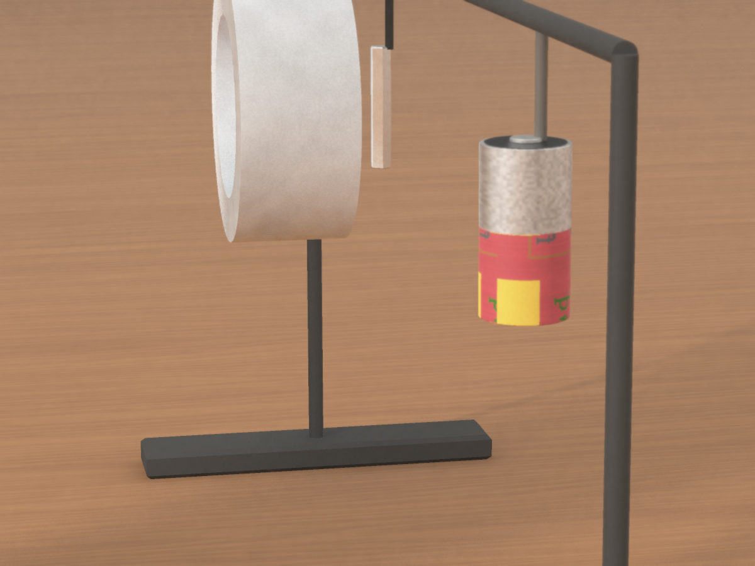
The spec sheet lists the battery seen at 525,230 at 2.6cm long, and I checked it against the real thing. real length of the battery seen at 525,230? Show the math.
Real size ≈ 2.6 cm (your figure)
No estimate is needed, so the answer is 2.6 cm.
